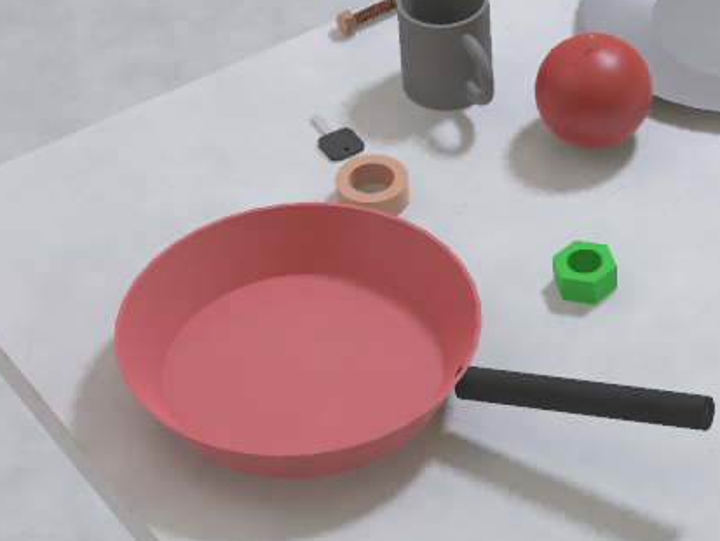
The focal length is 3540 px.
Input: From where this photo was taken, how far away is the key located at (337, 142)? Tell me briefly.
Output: Around 8.2ft.
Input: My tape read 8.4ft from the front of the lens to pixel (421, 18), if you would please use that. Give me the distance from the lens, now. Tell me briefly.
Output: Using the given value, 8.4ft.
